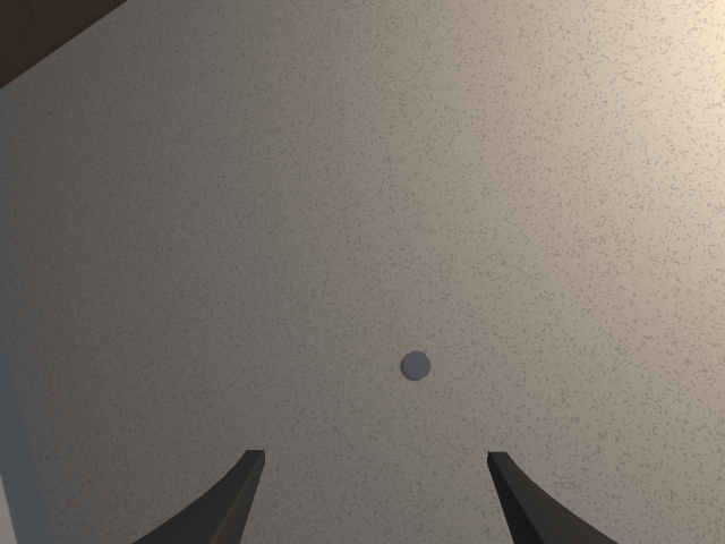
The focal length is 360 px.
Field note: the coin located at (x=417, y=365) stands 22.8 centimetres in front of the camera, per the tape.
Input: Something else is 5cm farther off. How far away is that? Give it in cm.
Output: 27.8cm.
